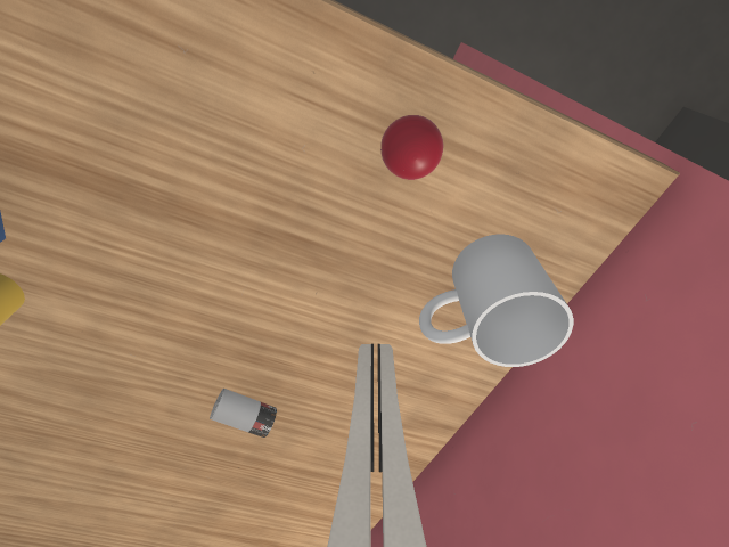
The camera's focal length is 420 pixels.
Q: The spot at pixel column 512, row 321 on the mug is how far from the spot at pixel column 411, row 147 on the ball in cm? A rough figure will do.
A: Between the spot at pixel column 411, row 147 on the ball and the spot at pixel column 512, row 321 on the mug, the distance is 18 cm.
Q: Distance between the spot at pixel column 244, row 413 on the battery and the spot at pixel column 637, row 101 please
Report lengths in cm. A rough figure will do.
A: The distance from the spot at pixel column 244, row 413 on the battery to the spot at pixel column 637, row 101 is 129 cm.
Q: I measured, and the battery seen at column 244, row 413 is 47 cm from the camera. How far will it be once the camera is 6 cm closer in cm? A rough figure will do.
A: Going by the figure you gave, it's 41 cm.
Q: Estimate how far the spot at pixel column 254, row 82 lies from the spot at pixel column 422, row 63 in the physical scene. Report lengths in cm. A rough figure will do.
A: The segment joining the spot at pixel column 422, row 63 and the spot at pixel column 254, row 82 has a length of 12 cm.
